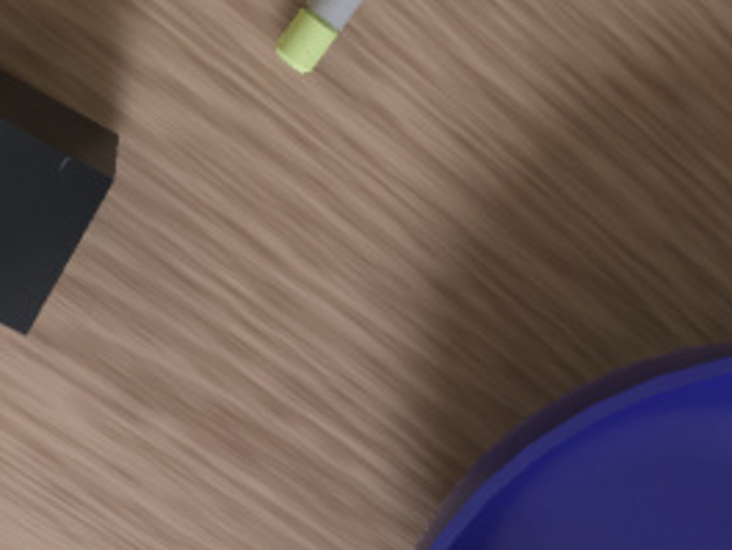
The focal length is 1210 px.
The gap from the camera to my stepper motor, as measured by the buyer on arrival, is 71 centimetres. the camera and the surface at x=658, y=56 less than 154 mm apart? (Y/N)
N.
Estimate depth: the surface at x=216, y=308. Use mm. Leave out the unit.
239
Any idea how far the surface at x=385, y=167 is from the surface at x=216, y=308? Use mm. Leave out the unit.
42
